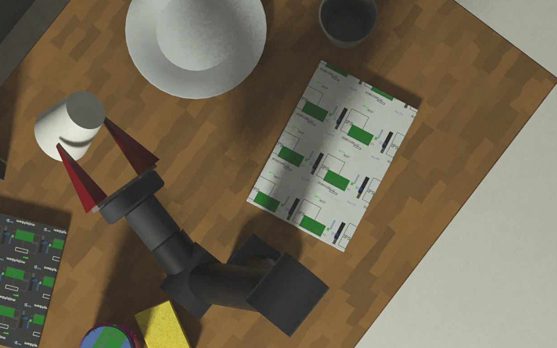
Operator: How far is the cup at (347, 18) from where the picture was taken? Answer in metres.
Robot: 2.49m from the camera.
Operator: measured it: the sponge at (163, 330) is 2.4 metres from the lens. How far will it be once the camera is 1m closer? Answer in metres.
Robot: Going by the figure you gave, it's 1.4m.
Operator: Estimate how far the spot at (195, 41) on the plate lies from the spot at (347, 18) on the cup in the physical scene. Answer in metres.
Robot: 0.23m
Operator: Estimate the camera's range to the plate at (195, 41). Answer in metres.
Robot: The camera is 2.47m from the plate at (195, 41).
